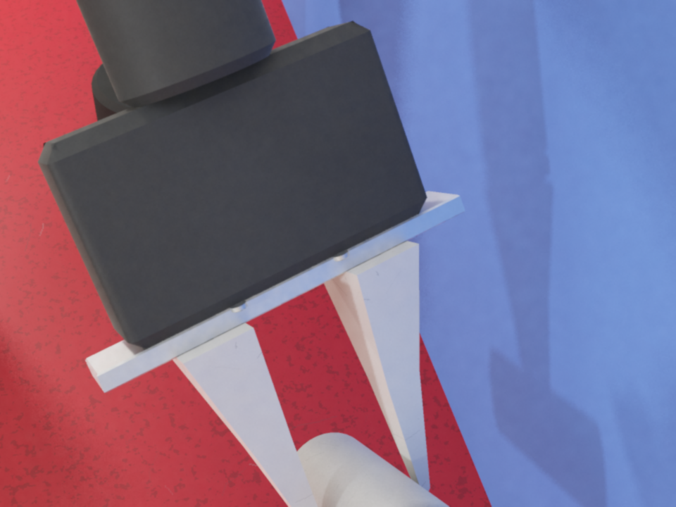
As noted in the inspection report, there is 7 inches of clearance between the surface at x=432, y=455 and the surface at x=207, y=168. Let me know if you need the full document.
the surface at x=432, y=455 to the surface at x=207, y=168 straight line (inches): 7
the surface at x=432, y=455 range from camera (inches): 13
